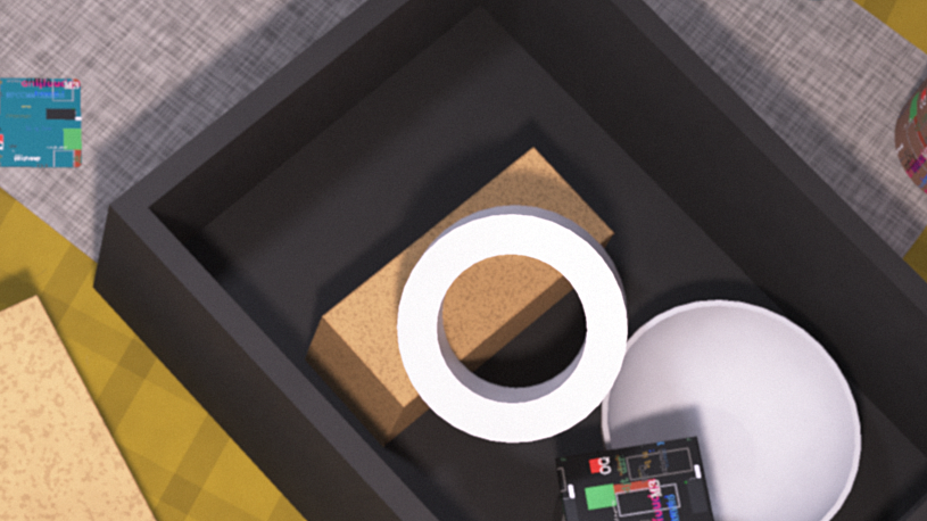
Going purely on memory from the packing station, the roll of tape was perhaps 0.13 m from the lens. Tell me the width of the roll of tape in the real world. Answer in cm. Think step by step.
Depth ≈ 145.7 cm
Opposite edges: (398, 323), (626, 323)
Span in pixels = 626 - 398 = 228 px
Focal length ≈ 2910 px
Real span = depth × span in pixels / focal length = 145.7 × 228 / 2910 = 11.4 cm
